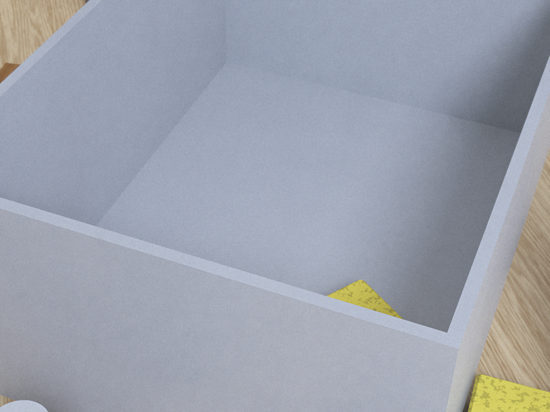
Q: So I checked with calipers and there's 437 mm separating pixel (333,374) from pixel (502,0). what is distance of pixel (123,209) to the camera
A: 845 mm.
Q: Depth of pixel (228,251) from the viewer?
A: The depth is 809 mm.
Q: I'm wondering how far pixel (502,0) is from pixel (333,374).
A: It's 437 mm, as stated.
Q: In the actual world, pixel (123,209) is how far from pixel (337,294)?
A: Straight line: 215 mm.
